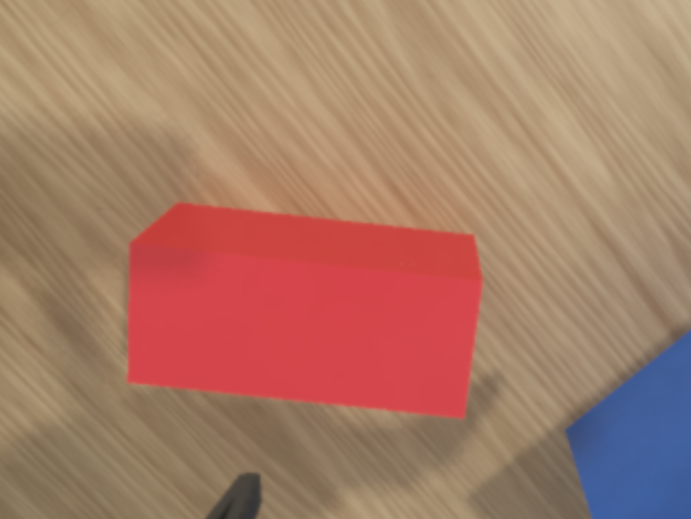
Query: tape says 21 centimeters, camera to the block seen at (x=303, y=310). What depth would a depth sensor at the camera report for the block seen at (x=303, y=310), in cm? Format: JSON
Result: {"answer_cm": 21}
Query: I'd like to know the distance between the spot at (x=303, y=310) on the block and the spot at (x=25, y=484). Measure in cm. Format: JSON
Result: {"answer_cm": 12}
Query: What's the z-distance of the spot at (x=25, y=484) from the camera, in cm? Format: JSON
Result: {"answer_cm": 27.7}
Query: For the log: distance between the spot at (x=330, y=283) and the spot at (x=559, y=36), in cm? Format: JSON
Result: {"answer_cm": 8.5}
